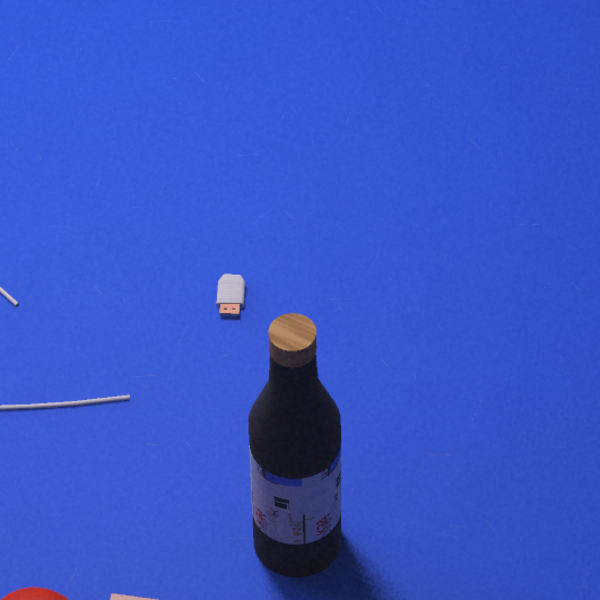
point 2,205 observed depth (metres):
2.3
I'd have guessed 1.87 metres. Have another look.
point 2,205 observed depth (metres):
2.3
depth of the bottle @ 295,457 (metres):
1.99
